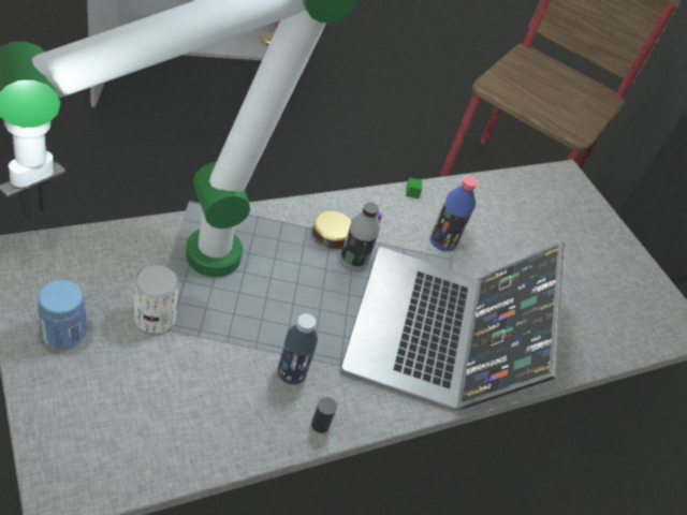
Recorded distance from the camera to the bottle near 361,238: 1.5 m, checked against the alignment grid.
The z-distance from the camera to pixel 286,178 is 2.73 m.
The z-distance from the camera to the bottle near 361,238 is 1.5 m.
